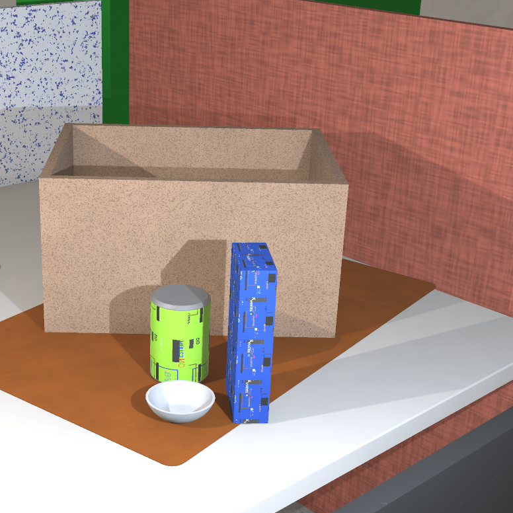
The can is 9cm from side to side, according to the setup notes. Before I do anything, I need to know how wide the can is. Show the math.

True span = 9.0 cm, as given
So the width is 9.0 cm.
